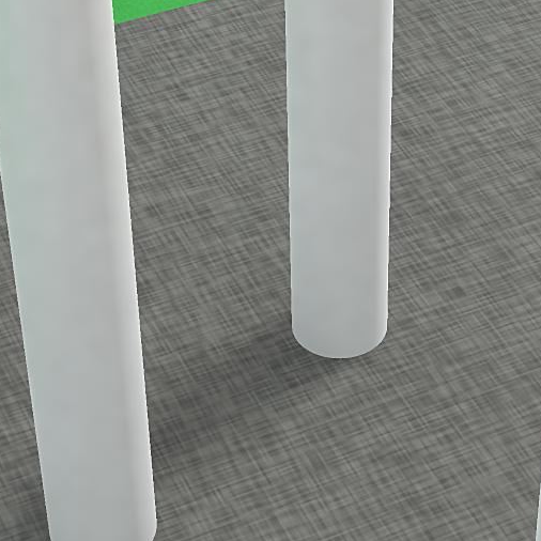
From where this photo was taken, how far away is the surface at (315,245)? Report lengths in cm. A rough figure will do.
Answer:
57 cm
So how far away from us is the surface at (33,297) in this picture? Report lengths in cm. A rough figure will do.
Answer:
48 cm
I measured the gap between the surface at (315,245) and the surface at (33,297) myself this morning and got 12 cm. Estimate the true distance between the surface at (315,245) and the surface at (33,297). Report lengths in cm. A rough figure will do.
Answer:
12 cm
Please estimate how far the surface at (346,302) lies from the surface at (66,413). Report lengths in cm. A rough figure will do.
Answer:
12 cm
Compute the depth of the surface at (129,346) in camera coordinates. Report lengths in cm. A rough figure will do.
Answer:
52 cm
